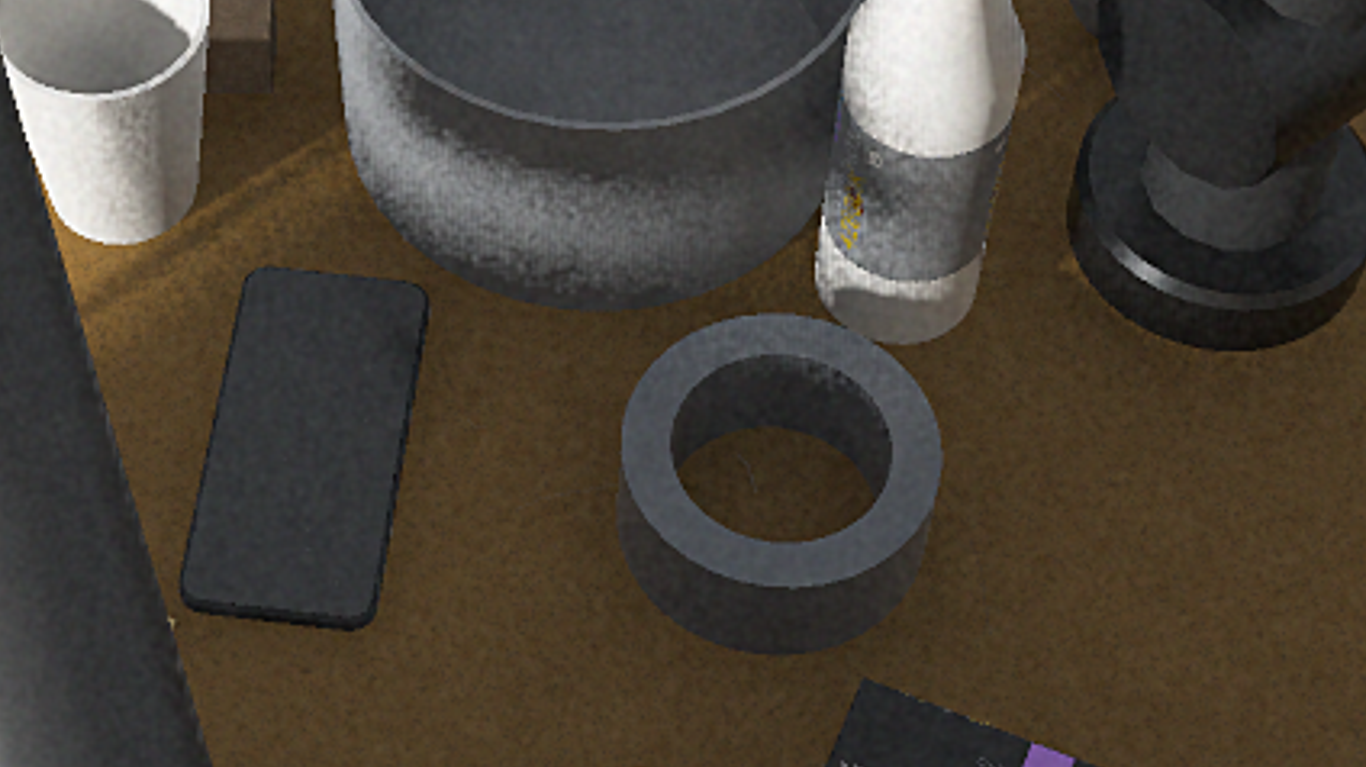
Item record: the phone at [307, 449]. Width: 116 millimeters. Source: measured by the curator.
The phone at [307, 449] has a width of 116 millimeters.
